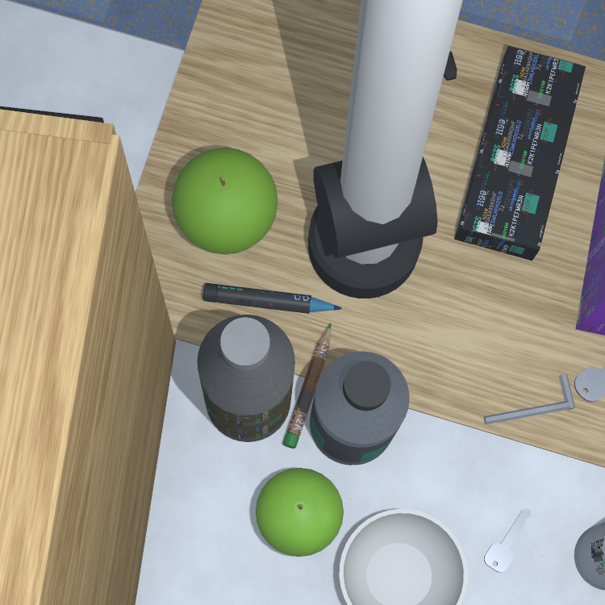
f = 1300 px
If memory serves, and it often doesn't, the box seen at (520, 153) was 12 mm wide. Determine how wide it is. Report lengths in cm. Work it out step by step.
Distance ≈ 98.8 cm
Endpoints: (480, 142), (561, 164)
Span in pixels = √((561 - 480)² + (164 - 142)²) = 84 px
Actual span = distance · span in pixels / focal length = 98.8 · 84 / 1300 = 6.4 cm
